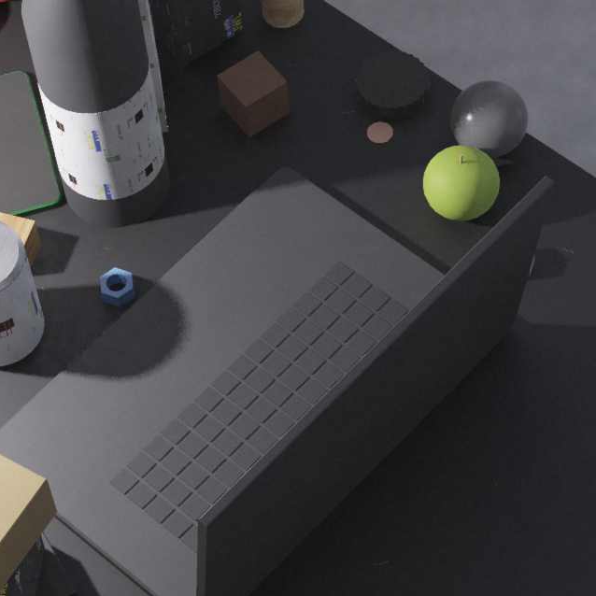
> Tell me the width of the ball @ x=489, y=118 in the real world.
Somewhere near 6 centimetres.
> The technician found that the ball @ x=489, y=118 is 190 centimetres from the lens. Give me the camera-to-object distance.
The camera is 190 centimetres from the ball @ x=489, y=118.
